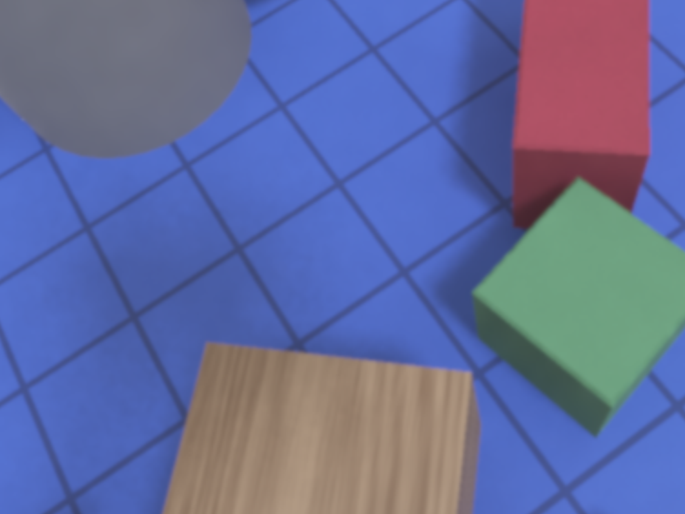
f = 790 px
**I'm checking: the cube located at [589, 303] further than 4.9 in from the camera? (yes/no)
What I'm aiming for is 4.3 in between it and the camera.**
yes

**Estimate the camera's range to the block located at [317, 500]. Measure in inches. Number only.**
5.2

